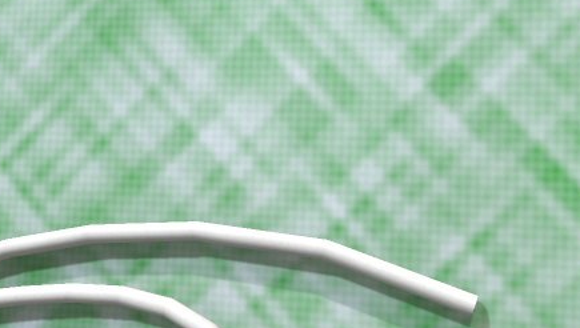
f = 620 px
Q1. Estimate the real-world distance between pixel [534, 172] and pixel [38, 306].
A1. In the real scene, pixel [534, 172] and pixel [38, 306] are separated by 0.107 meters, point to point.

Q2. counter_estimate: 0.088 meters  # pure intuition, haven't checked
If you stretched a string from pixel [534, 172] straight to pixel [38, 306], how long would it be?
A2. Going straight from pixel [534, 172] to pixel [38, 306] covers 0.107 meters.

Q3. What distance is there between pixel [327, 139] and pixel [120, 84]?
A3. From pixel [327, 139] to pixel [120, 84] it is 0.047 meters.

